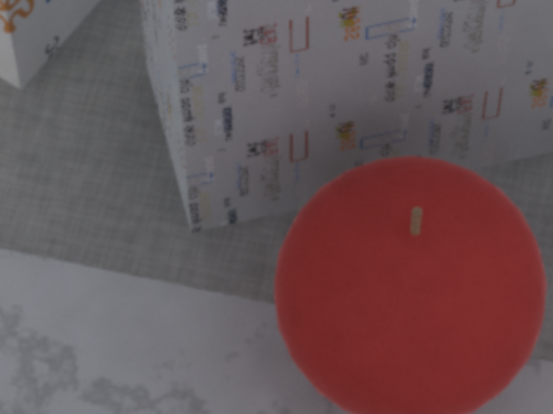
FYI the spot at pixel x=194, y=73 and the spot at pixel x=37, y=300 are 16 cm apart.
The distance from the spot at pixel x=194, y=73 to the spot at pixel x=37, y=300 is 16 cm.
